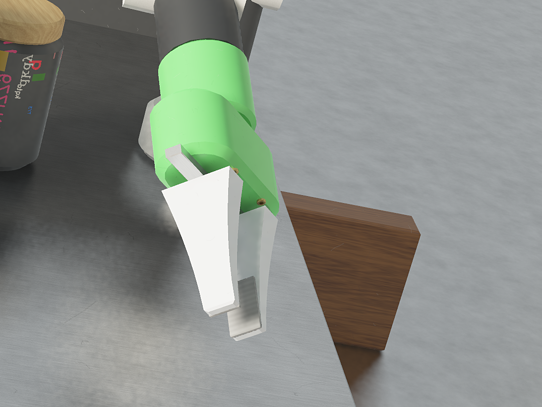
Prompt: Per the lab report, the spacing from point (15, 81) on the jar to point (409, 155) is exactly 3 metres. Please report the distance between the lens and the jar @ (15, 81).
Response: 1.343 metres

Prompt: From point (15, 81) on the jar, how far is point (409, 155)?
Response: 3 metres

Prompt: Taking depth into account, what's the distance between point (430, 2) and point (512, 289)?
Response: 1.905 metres

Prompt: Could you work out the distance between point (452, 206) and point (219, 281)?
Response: 3.088 metres

